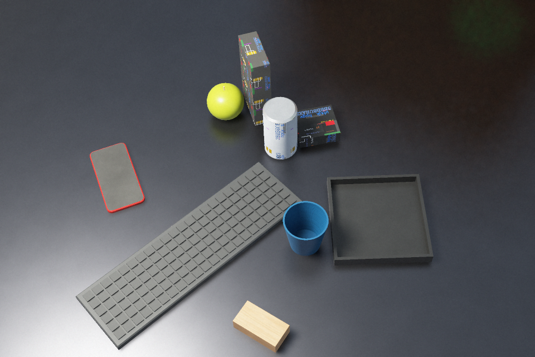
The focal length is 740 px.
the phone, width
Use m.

Just about 0.07 metres.

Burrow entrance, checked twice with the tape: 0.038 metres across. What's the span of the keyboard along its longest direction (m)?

Roughly 0.43 metres.

